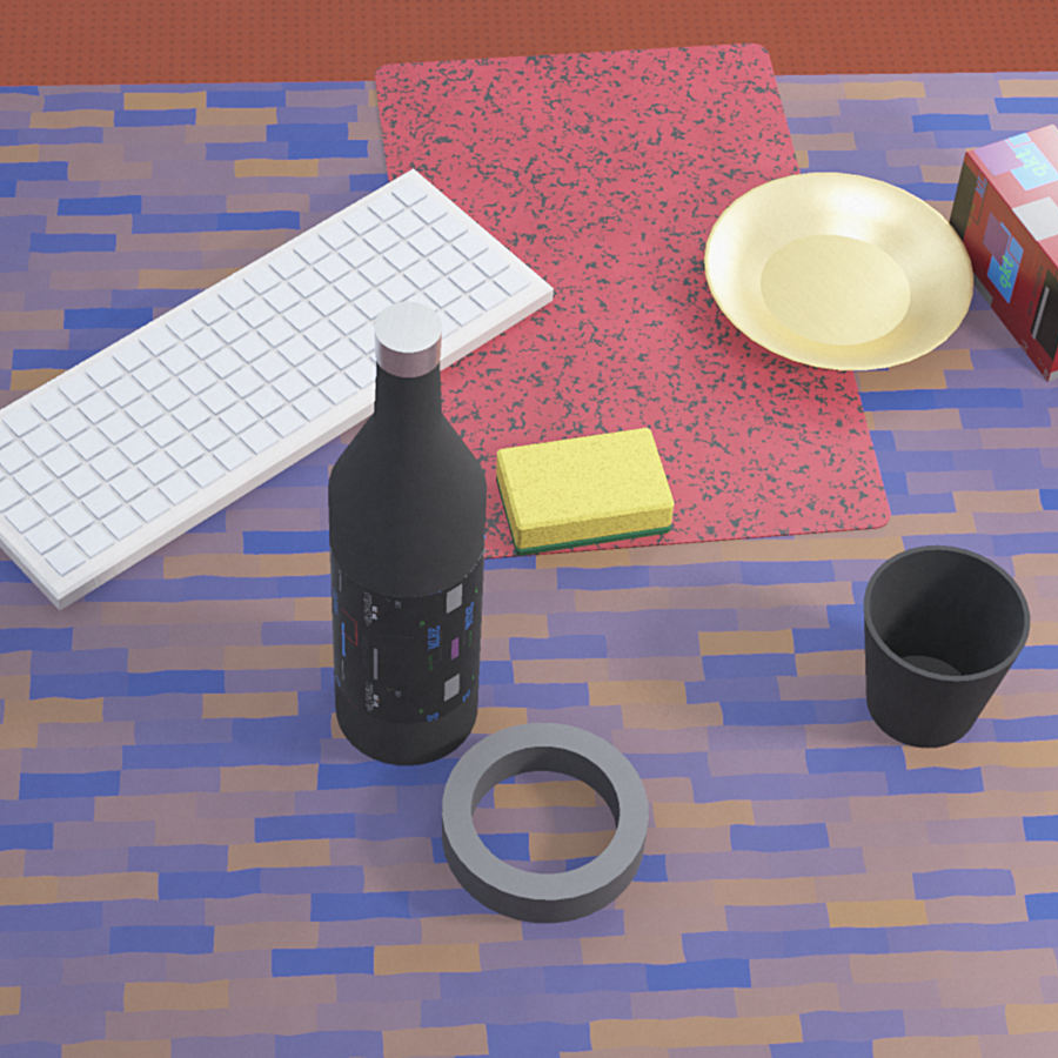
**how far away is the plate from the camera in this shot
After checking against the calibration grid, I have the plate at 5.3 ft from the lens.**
5.3 ft.

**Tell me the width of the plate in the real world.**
About 0.5 ft.

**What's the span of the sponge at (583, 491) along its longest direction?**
About 0.3 ft.

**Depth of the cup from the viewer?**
About 4.7 ft.

